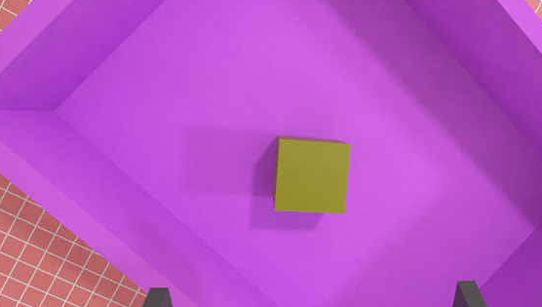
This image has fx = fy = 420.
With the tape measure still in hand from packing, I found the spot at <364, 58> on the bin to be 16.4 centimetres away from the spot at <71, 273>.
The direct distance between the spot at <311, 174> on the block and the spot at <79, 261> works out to 11.4 centimetres.
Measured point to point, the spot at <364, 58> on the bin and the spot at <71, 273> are 16.4 centimetres apart.
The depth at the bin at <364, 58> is 19.3 centimetres.
